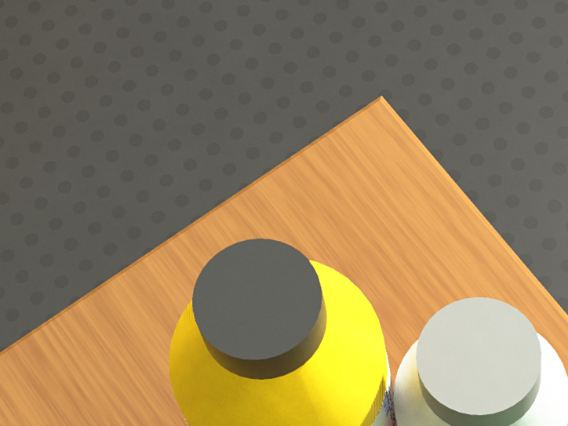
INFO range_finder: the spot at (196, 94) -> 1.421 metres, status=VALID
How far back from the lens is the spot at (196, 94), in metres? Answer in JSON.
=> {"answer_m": 1.421}
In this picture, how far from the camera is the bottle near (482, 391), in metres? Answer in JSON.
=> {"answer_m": 0.449}
